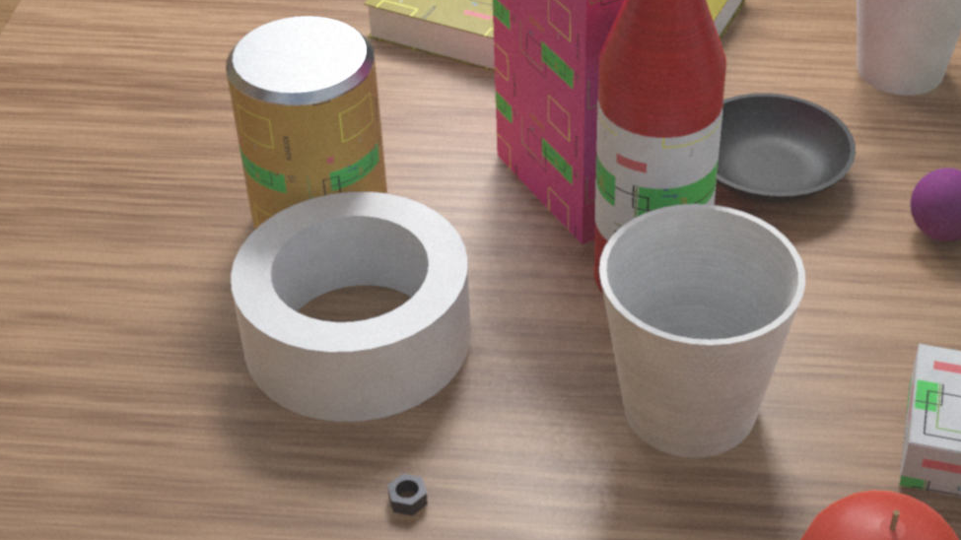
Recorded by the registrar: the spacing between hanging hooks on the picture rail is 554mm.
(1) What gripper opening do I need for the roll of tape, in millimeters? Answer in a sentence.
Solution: The width of the roll of tape is 109mm.
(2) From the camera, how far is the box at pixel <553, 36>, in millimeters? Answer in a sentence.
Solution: The range from the camera to the box at pixel <553, 36> is 758mm.
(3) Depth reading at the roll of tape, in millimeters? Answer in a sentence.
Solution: Relative to the camera, the roll of tape sits at a depth of 692mm.
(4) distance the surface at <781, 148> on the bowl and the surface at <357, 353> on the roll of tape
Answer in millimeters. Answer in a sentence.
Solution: Measured in 3D, the distance from the surface at <781, 148> on the bowl to the surface at <357, 353> on the roll of tape is 305mm.
